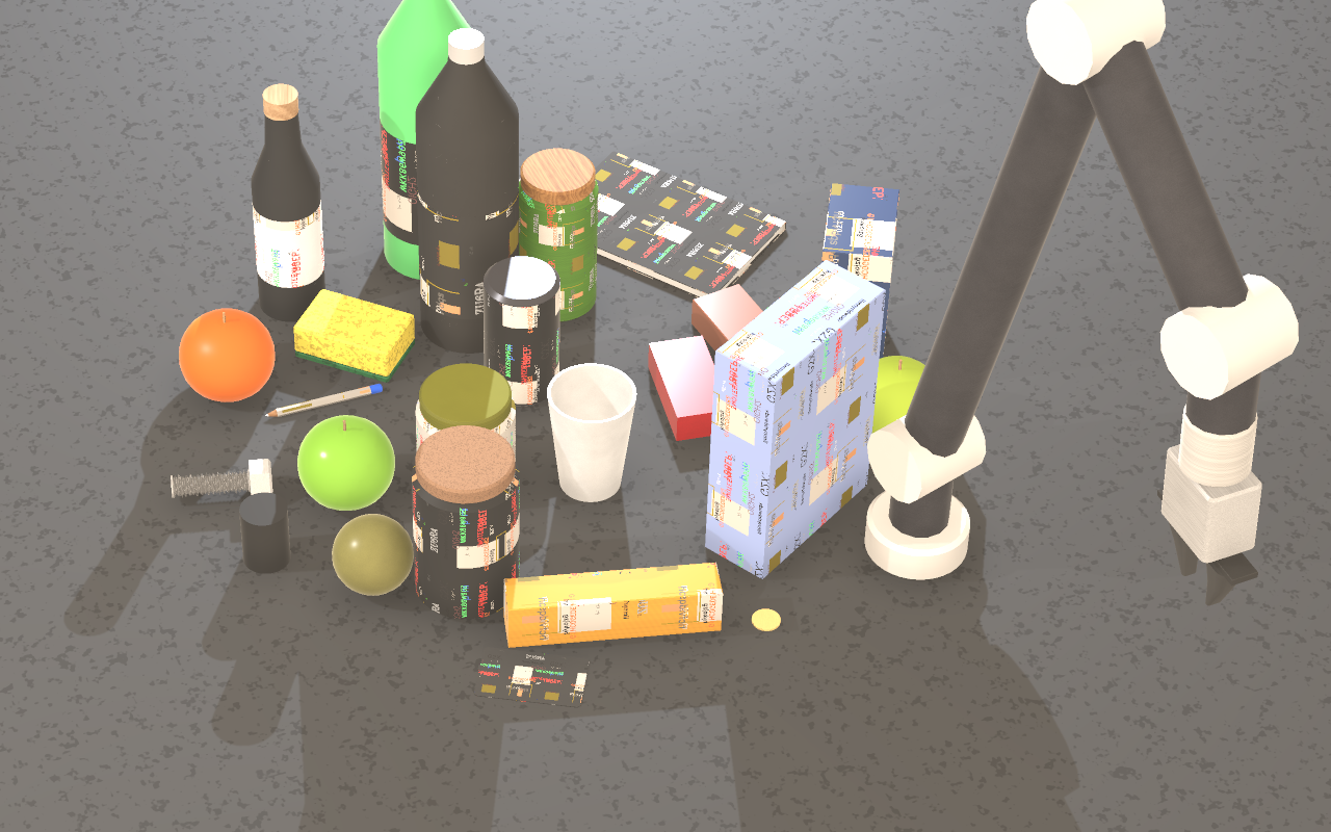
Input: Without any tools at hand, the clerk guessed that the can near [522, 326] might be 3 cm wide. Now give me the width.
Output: 6 cm
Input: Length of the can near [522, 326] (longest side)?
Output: 13 cm
